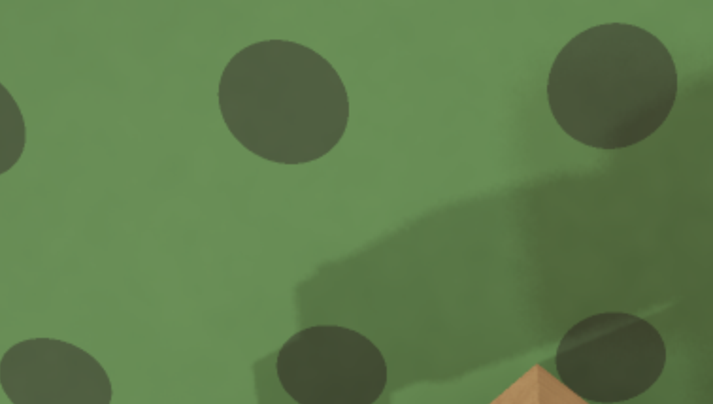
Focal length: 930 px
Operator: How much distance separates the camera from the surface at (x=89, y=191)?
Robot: Approximately 5.7 inches
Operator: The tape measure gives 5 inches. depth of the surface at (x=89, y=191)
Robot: 5 inches
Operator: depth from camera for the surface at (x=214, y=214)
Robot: Approximately 5 inches
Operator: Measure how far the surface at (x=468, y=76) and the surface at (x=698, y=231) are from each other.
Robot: Approximately 1.4 inches
